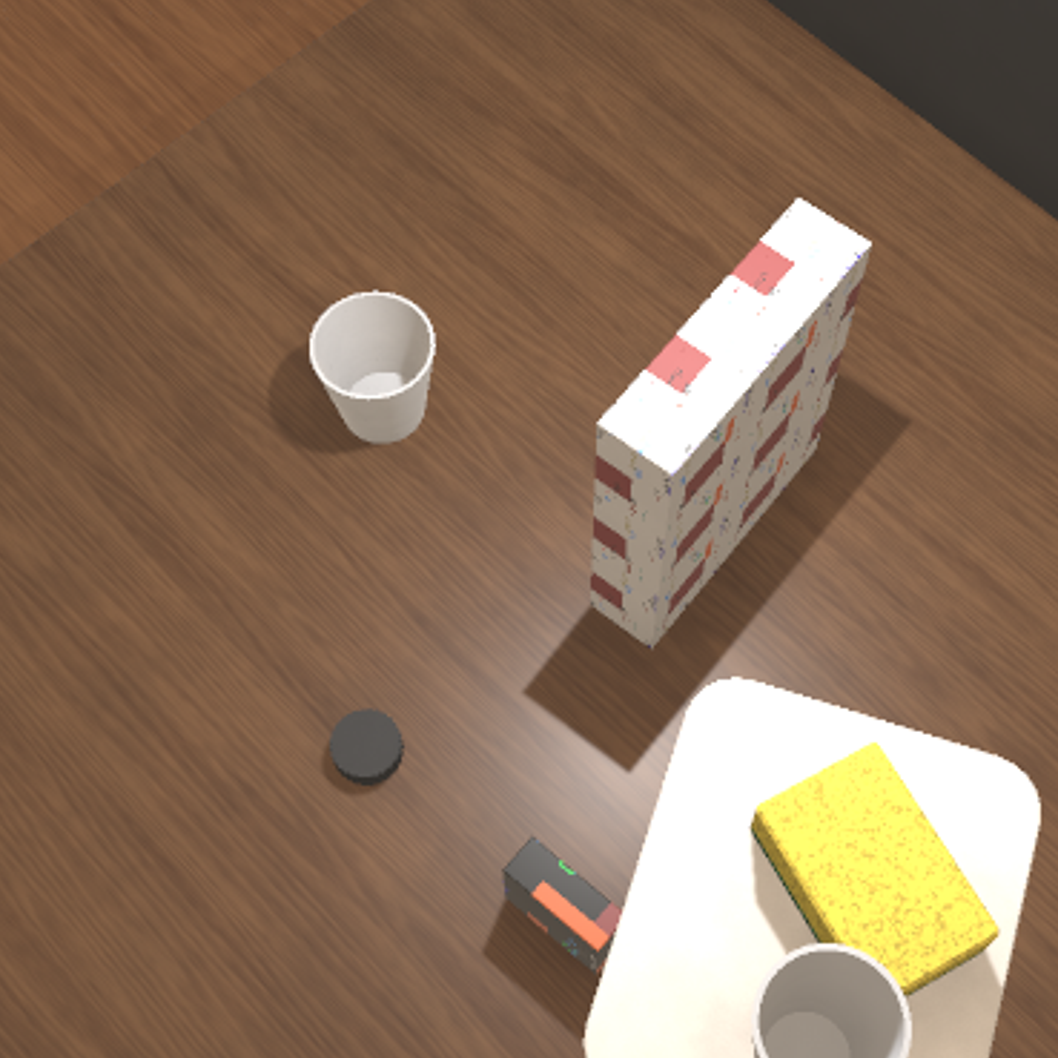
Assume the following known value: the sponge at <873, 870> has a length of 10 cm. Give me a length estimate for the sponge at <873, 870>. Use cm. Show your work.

Physical span ≈ 10.0 cm (as stated)
Answer: 10.0 cm
